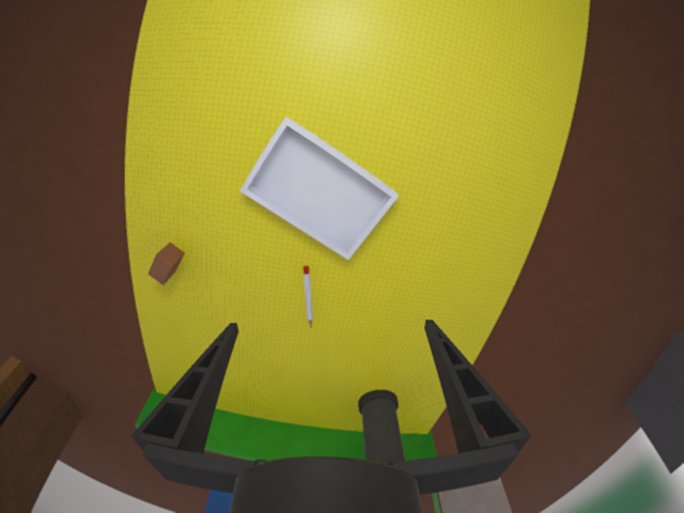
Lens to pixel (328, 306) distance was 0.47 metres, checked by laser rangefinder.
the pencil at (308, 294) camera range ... 0.451 metres.
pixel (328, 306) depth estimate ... 0.47 metres.
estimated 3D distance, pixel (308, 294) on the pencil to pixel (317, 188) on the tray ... 0.156 metres.
